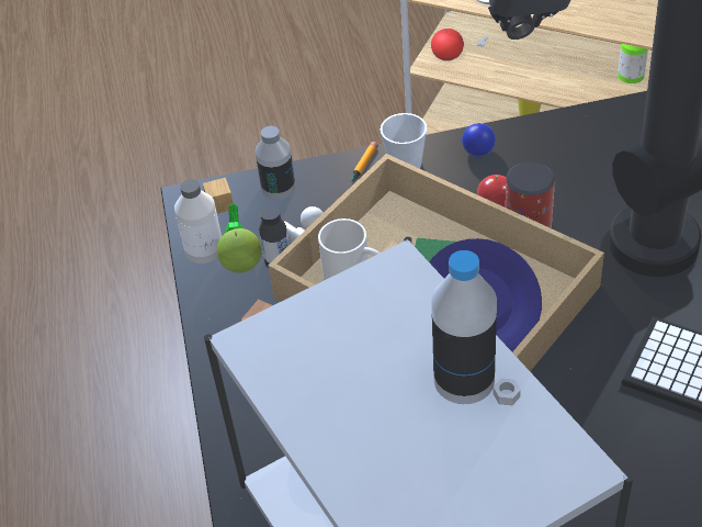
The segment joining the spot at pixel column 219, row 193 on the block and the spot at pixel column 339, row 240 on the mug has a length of 24 cm.
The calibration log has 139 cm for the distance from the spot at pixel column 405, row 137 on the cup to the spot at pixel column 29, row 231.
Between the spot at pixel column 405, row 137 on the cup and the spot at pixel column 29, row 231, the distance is 139 cm.
